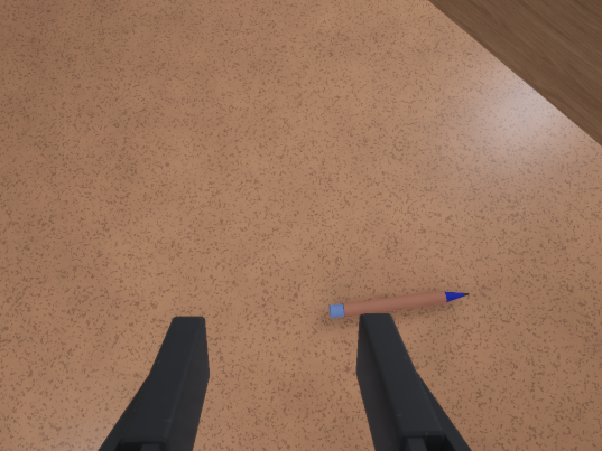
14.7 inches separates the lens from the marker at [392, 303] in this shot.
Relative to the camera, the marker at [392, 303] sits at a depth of 14.7 inches.
